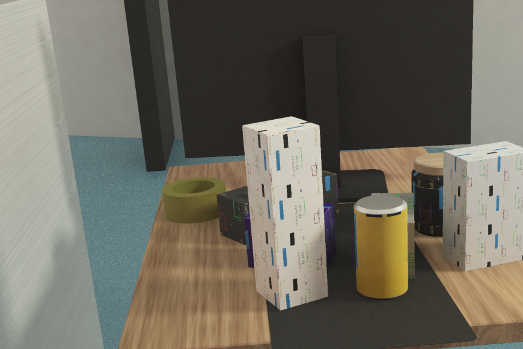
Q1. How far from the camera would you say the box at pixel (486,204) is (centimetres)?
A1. I'd say 100.7 cm.

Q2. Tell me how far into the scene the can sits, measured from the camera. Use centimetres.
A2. It's roughly 94.1 cm from the lens.

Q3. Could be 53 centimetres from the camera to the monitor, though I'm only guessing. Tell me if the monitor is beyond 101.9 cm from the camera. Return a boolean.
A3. True

